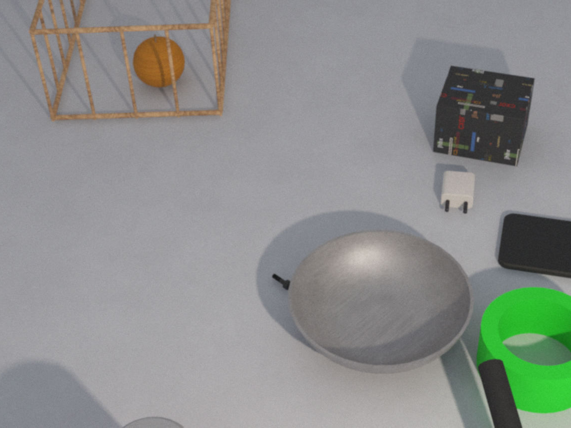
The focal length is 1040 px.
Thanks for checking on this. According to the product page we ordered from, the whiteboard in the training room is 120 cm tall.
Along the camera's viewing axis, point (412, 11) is 138.3 cm out.
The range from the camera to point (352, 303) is 101 cm.
